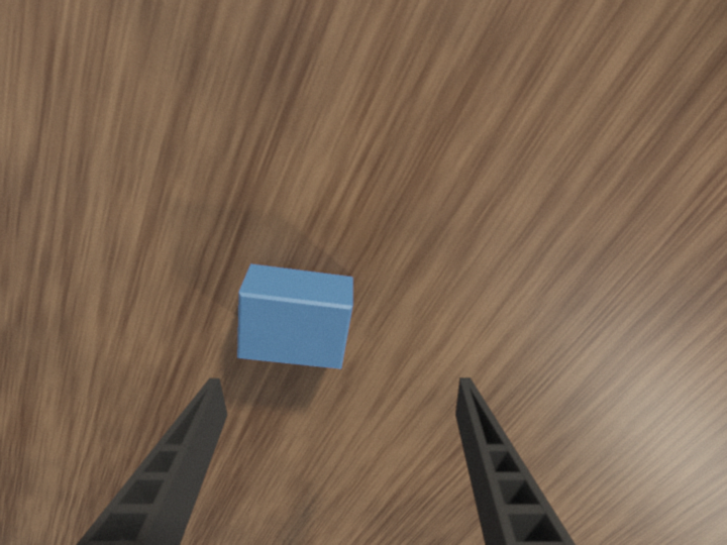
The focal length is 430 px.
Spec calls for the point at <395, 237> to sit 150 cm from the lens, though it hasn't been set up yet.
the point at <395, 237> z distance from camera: 19.6 cm
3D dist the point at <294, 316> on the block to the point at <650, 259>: 16.9 cm
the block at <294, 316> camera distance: 18.3 cm
